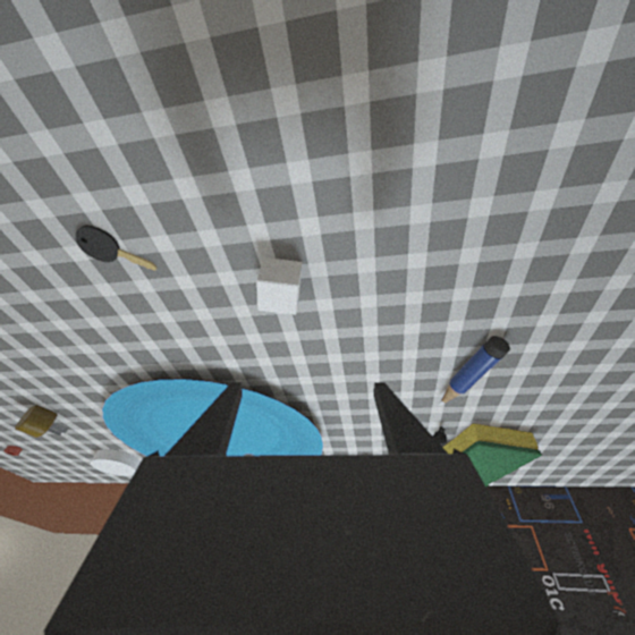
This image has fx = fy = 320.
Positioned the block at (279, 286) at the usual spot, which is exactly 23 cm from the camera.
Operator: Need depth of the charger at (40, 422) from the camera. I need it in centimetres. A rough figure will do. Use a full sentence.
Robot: Seen from the camera, the charger at (40, 422) lies at a depth of 43 cm.
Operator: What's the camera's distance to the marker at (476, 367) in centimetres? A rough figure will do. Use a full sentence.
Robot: The distance between the lens and the marker at (476, 367) is 31 cm.
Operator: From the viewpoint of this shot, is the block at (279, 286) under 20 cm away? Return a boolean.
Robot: false
